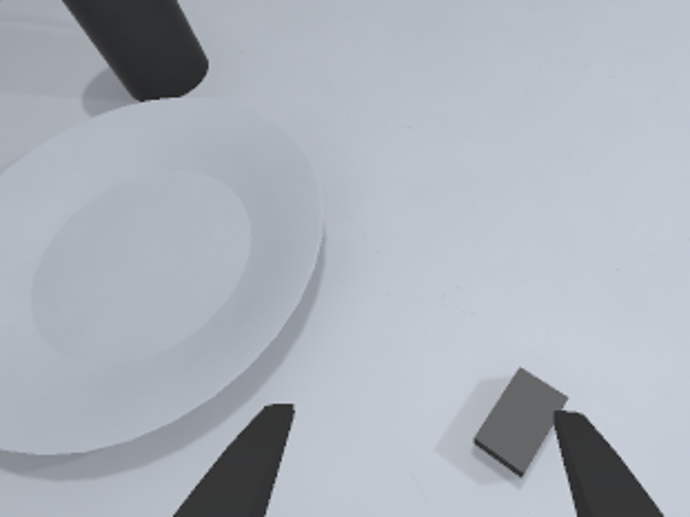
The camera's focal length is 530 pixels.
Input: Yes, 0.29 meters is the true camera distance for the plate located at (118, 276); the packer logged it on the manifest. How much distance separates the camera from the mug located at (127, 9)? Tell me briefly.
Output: Depth: 0.307 meters.
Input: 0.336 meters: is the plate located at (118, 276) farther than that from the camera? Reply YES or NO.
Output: NO
